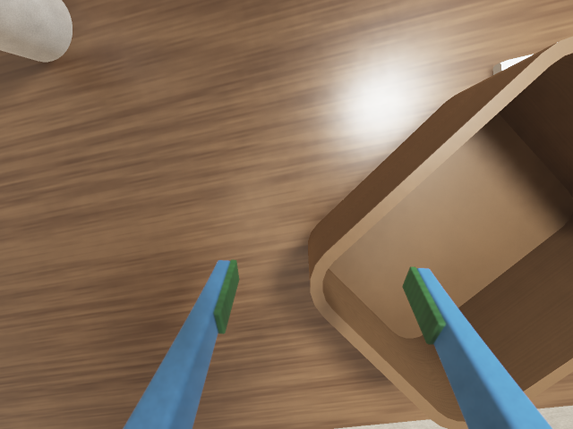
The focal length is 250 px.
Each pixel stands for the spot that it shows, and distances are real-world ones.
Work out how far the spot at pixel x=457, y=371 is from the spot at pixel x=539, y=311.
16.8 centimetres
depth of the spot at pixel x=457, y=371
6.3 centimetres
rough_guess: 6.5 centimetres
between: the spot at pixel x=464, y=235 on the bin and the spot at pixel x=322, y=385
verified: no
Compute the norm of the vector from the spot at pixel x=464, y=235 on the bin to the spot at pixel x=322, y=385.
19.1 centimetres
